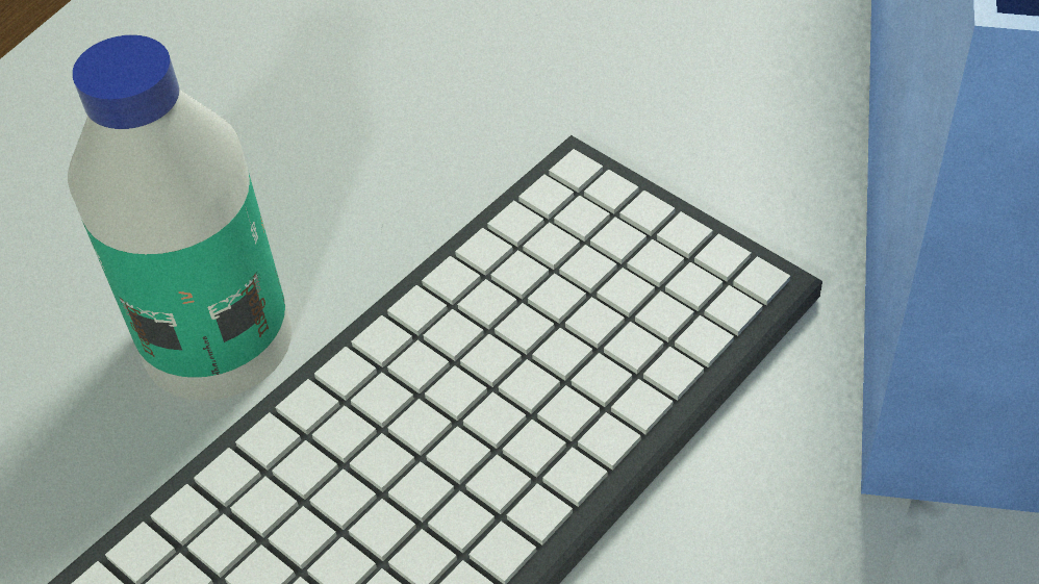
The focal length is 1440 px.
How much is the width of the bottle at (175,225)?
5.6 cm.
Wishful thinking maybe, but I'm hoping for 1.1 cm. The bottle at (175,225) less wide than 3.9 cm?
No.
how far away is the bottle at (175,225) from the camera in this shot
47.2 cm.
